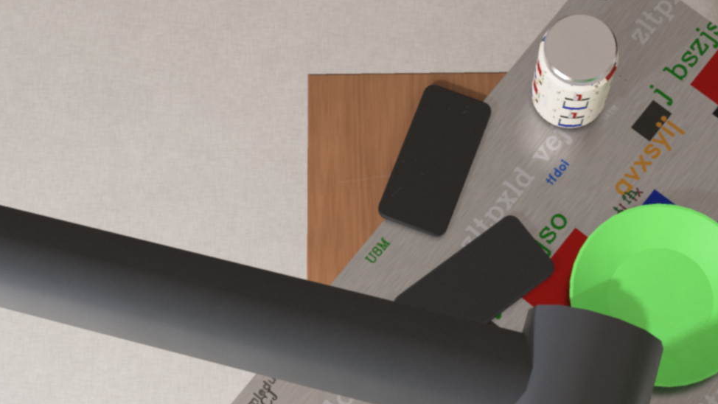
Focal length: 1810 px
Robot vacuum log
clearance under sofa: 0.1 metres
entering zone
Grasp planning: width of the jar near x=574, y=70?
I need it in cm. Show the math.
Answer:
Distance: about 176.2 cm
Opposite edges: (537, 58), (611, 82)
Apparent size = sqrt((611 - 537)^2 + (82 - 58)^2) = 78 px
True size = distance * apparent size / focal length = 176.2 * 78 / 1810 = 7.6 cm
